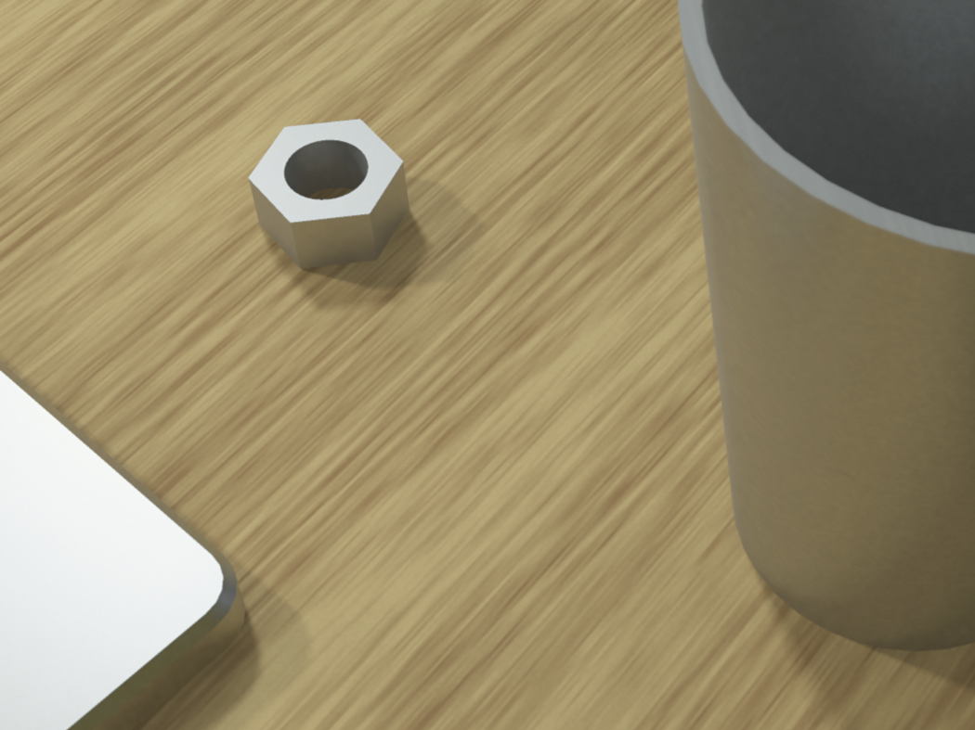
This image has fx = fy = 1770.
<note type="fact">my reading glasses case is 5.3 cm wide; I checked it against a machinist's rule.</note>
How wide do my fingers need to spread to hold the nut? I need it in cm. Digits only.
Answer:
2.9
